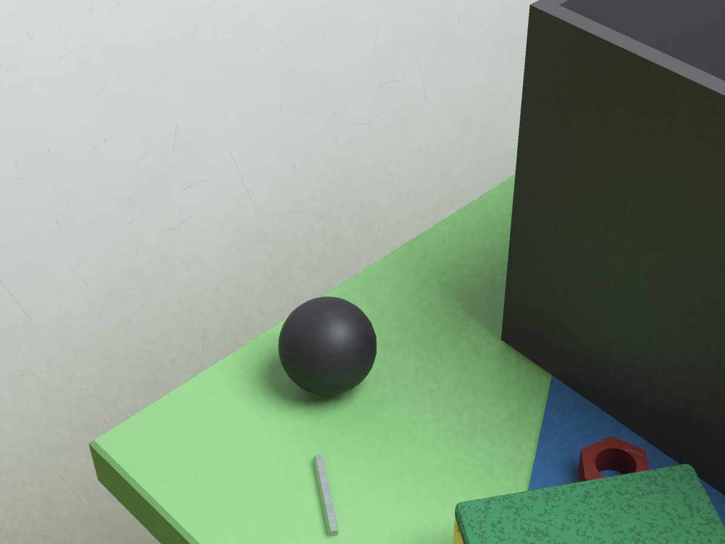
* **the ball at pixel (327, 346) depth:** 19.1 inches.
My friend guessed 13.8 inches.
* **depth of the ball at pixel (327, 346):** 19.1 inches.
